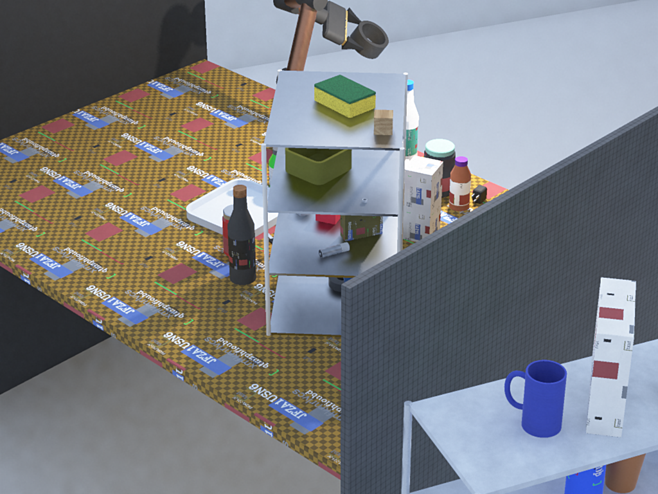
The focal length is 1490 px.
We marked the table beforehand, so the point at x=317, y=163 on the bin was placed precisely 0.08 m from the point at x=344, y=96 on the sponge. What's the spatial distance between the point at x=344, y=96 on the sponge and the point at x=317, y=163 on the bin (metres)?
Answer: 0.08 m
